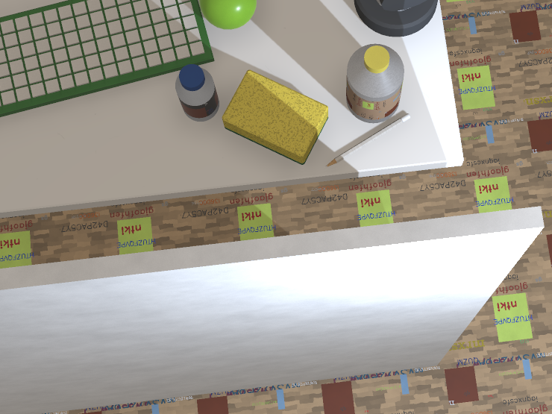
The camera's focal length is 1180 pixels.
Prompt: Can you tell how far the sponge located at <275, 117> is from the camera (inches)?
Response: 58 inches

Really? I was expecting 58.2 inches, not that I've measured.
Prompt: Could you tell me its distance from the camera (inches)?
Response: 58 inches

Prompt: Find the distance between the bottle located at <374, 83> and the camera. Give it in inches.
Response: 55.1 inches

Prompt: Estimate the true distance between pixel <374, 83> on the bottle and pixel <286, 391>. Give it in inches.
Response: 38.6 inches

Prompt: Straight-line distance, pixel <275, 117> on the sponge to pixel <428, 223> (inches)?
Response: 16.8 inches

